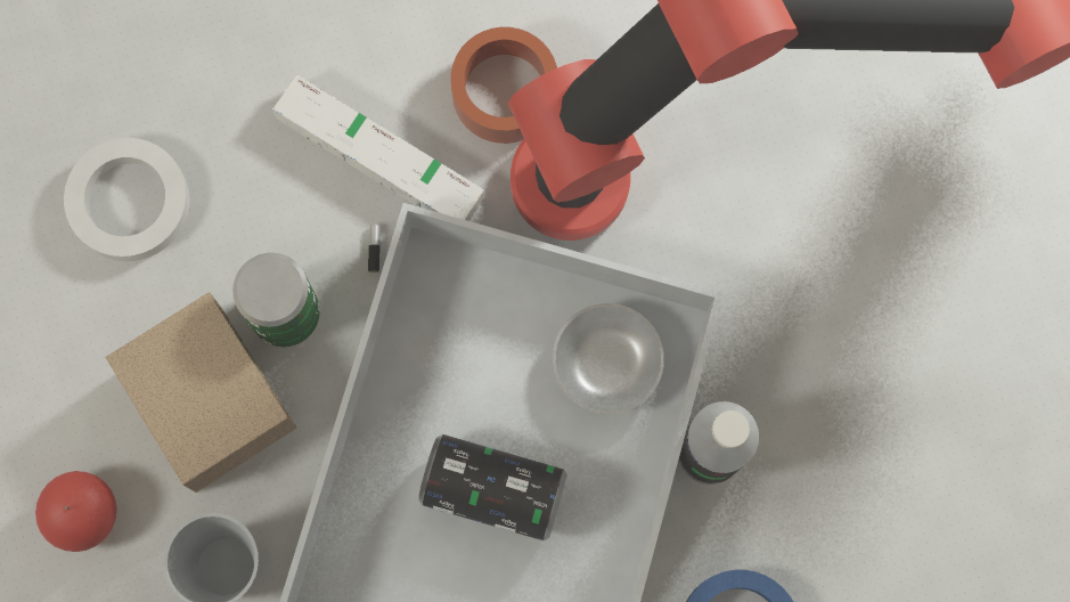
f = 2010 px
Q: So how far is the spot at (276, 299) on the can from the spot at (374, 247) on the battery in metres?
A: around 0.15 m
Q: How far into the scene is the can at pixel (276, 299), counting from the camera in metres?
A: around 1.76 m
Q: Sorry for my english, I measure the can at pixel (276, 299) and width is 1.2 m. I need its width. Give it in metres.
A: It looks closer to 0.06 m, so I'd double-check that 1.2 m.
